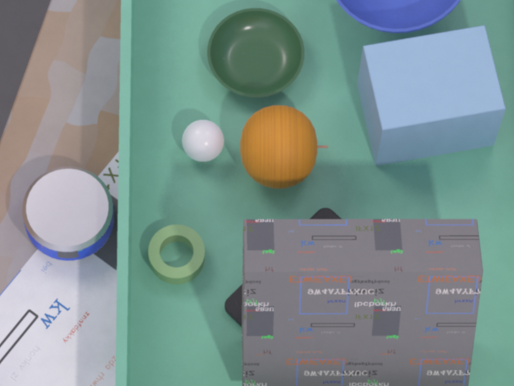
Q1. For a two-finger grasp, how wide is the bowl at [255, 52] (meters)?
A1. 0.09

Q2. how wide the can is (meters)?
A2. 0.08

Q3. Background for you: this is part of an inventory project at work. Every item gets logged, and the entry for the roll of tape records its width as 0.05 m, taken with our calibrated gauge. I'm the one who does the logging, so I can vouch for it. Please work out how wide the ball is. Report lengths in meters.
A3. 0.04

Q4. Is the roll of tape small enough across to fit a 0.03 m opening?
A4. no

